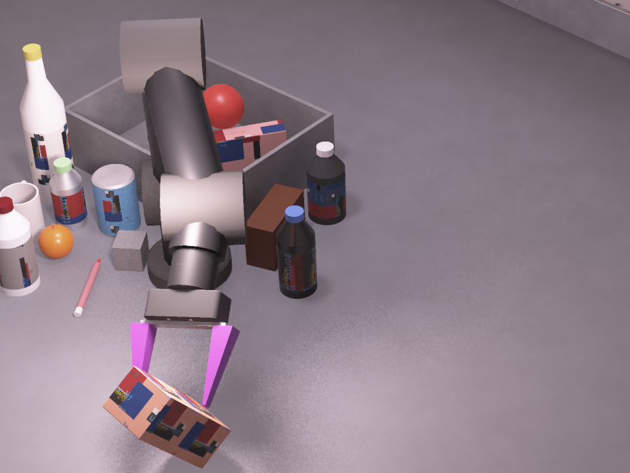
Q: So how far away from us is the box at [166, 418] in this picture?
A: 186 centimeters
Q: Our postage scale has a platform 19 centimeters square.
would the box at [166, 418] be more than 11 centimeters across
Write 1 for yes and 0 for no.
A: 0
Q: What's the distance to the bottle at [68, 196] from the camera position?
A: 245 centimeters
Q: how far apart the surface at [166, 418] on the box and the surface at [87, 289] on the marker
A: 54 centimeters
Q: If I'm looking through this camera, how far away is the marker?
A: 235 centimeters
